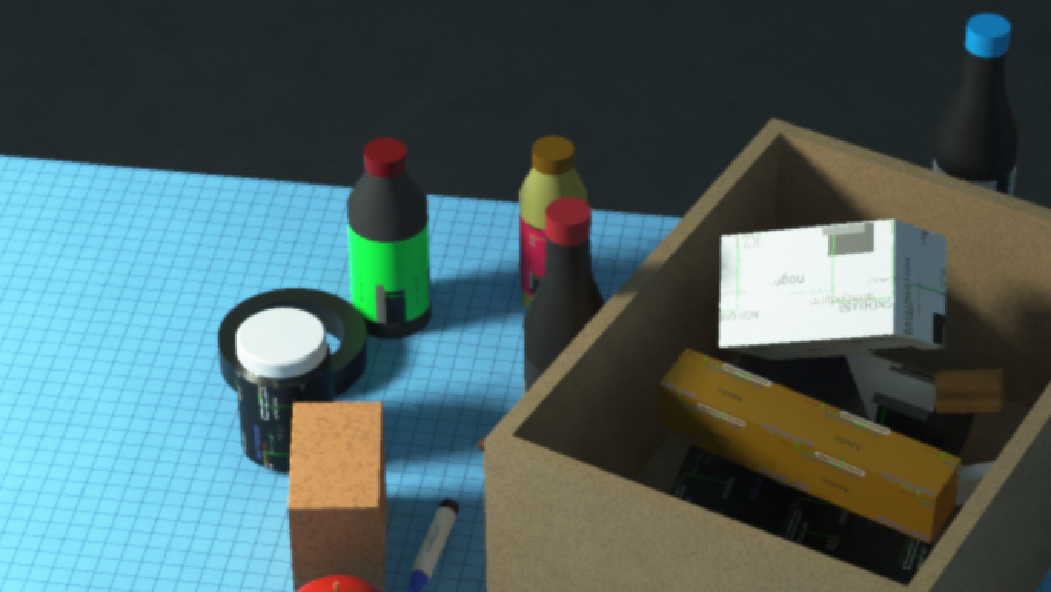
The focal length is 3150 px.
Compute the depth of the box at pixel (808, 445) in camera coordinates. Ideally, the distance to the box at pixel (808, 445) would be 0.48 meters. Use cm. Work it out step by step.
Physical size ≈ 5.8 cm
Edge pixels: (790, 485), (823, 404)
Apparent size = √((823 − 790)² + (485 − 404)²) = 87 px
Depth = focal length × physical size ÷ apparent size = 3150 × 5.8 ÷ 87 = 210.0 cm
